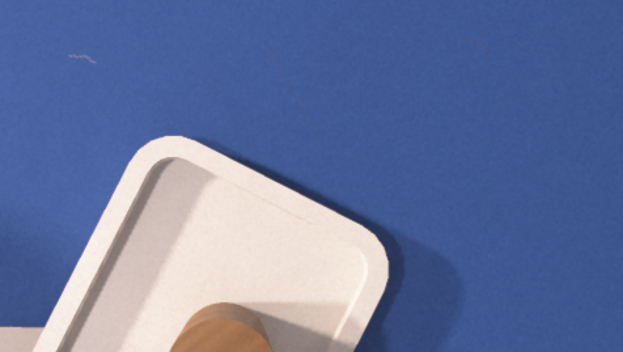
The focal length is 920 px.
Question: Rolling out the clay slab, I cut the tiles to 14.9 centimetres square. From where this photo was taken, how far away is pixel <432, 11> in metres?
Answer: about 0.339 meters

